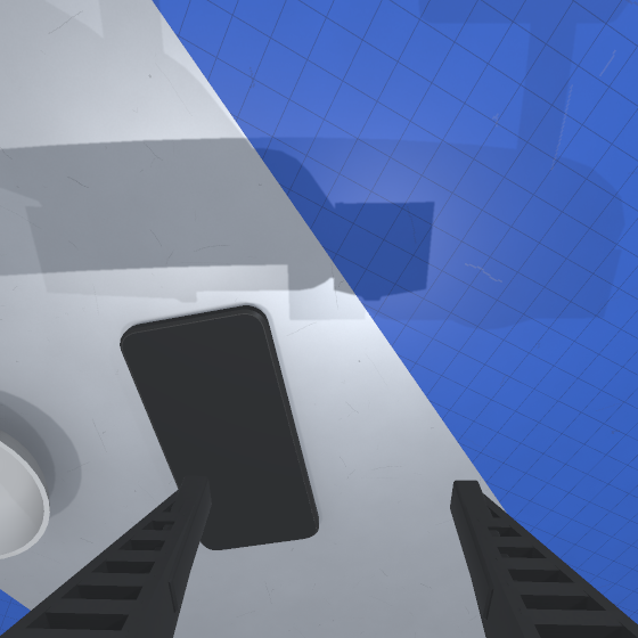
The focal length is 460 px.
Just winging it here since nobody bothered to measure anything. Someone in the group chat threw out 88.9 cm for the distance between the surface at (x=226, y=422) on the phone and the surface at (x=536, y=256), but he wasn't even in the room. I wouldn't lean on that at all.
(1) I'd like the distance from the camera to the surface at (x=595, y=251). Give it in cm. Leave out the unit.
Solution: 21.7
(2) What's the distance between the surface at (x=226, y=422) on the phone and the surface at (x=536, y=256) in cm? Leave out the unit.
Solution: 17.7
